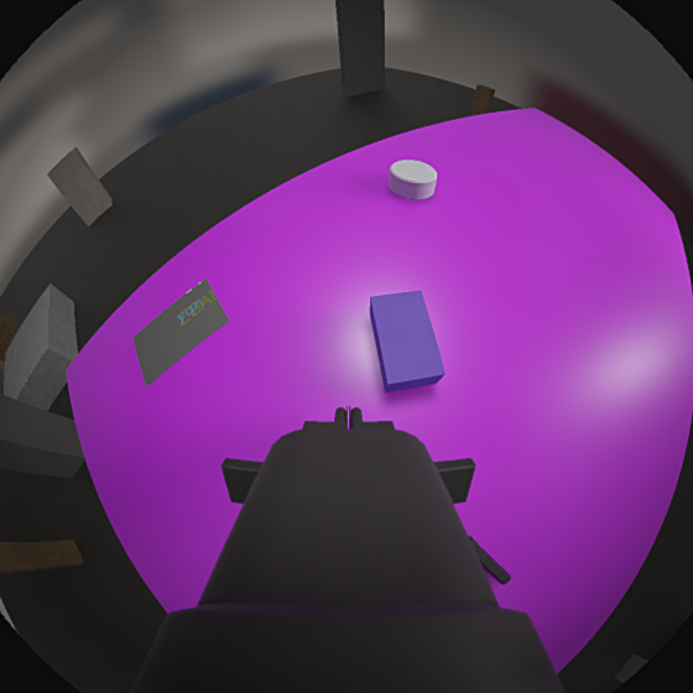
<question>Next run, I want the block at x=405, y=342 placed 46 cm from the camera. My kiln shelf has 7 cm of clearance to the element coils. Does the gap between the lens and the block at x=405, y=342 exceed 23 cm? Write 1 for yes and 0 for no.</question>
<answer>0</answer>
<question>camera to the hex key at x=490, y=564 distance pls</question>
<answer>10 cm, roughly.</answer>
